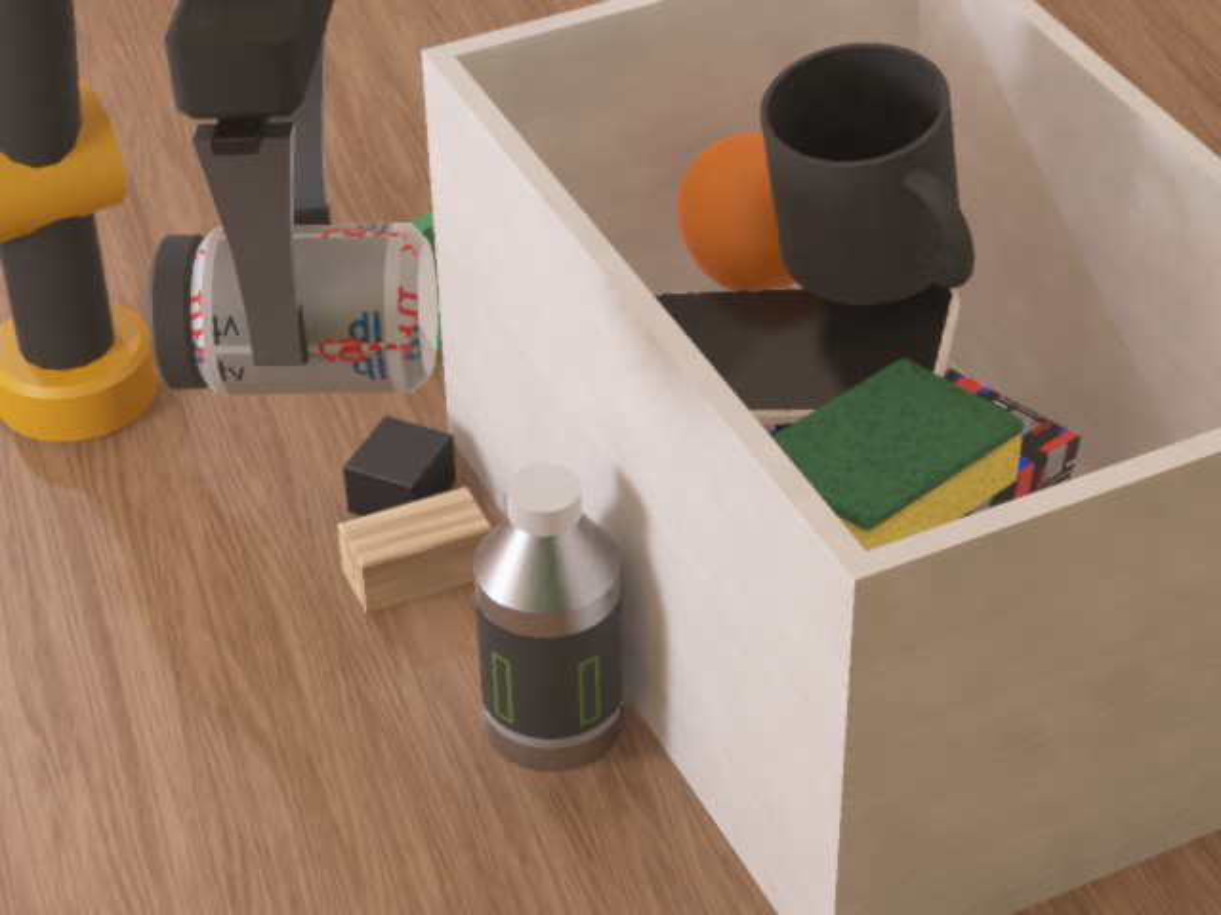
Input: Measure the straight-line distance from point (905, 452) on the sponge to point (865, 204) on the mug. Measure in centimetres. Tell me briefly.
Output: approx 11.2 cm
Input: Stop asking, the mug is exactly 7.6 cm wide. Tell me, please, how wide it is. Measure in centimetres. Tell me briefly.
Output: From what you told me, 7.6 cm.
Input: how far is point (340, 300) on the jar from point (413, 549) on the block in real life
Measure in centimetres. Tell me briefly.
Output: 28.3 cm
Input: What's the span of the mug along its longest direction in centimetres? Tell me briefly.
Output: 10.9 cm end to end.
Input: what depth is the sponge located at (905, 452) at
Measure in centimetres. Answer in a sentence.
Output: That's 102.8 cm.
